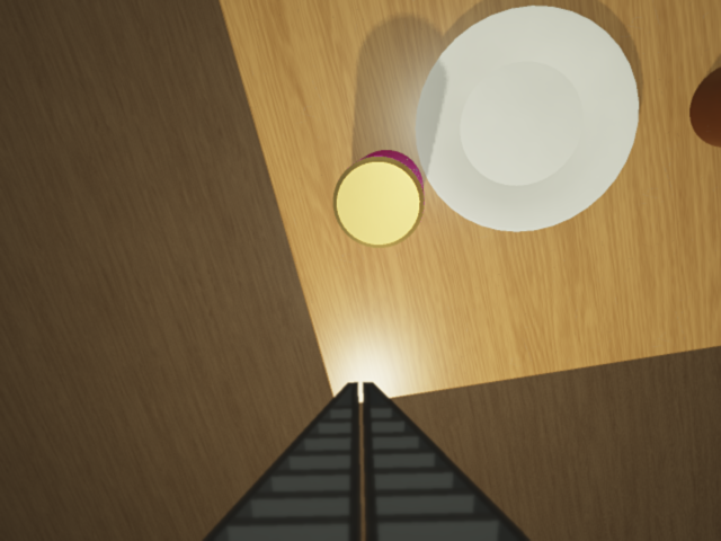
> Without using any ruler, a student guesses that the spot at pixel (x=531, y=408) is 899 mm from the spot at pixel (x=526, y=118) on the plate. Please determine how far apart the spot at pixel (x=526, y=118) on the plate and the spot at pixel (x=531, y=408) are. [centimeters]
111.3 cm
